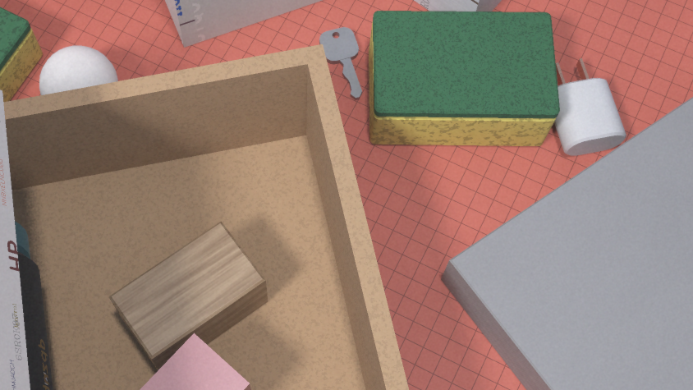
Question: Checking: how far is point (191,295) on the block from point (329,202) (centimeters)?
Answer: 7.8 cm

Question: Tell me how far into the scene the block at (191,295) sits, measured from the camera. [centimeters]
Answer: 43.8 cm

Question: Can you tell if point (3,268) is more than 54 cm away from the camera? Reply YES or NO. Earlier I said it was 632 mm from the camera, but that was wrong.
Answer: NO

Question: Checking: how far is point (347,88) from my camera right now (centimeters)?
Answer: 52.7 cm

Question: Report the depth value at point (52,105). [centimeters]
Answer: 43.2 cm

